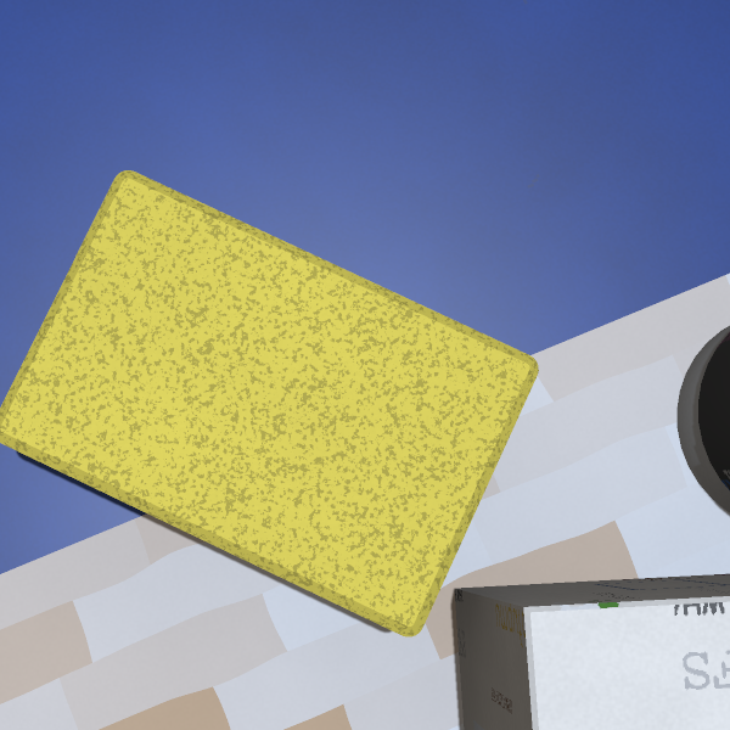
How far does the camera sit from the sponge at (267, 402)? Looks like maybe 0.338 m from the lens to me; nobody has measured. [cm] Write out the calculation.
Real span ≈ 8.6 cm
Endpoints: (55, 298), (479, 502)
Span in the image = √((479 - 55)² + (502 - 298)²) = 471 px
Focal length ≈ 1410 px
Distance from the camera = focal length · real span / span in the image = 1410 · 8.6 / 471 = 25.7 cm
